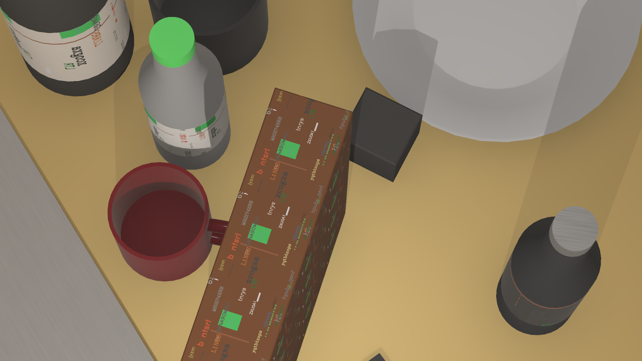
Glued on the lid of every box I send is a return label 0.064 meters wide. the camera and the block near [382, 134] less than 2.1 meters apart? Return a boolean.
true
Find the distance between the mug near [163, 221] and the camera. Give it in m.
I'd estimate 1.5 meters.
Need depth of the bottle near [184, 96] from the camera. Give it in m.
About 1.36 meters.
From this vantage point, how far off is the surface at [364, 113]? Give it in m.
The surface at [364, 113] sits about 1.48 meters away.
